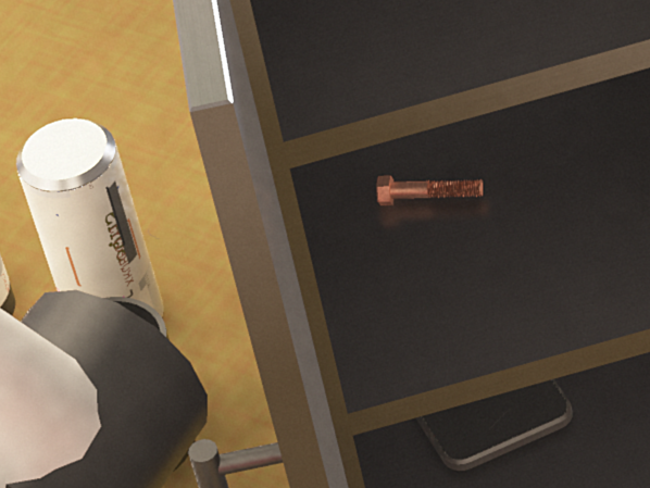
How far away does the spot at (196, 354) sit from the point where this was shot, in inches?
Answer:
approx. 59.6 in
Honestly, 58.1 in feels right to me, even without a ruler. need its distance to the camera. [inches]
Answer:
approx. 59.6 in
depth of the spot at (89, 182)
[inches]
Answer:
approx. 56.4 in
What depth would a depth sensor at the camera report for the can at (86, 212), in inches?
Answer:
approx. 56.9 in
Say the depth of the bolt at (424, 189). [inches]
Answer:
approx. 51.3 in
